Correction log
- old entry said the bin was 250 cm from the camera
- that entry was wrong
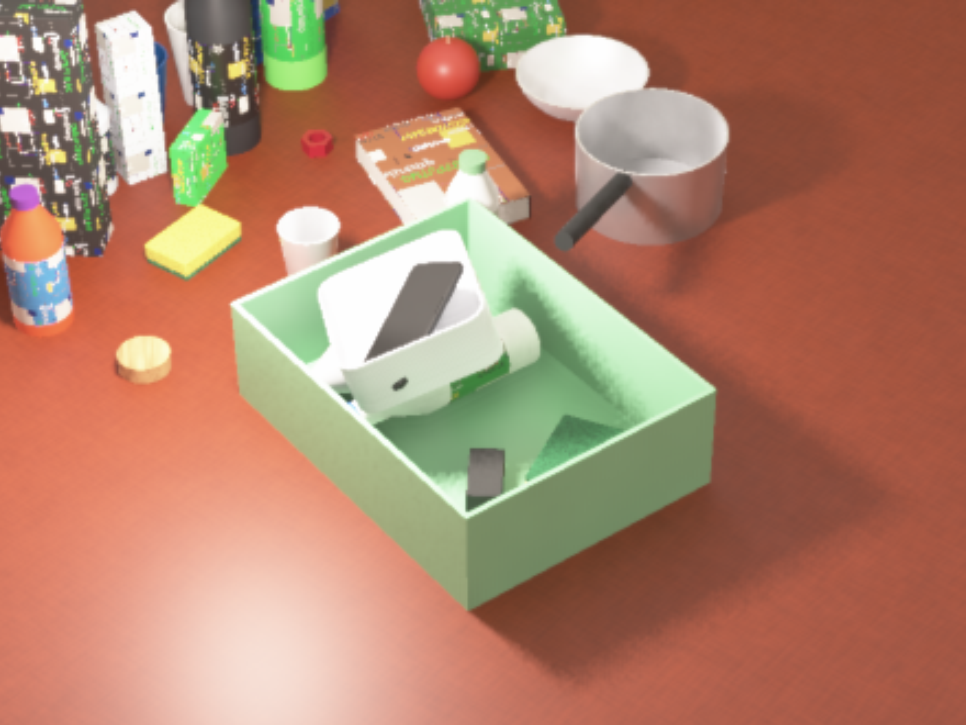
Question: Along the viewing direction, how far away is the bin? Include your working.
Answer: True size ≈ 16.3 cm
Edges: (334, 352), (482, 291)
Size in the image = sqrt((482 - 334)^2 + (352 - 291)^2) = 160 px
Focal length ≈ 2520 px
Depth = focal length * true size / size in the image = 2520 * 16.3 / 160 = 256.7 cm
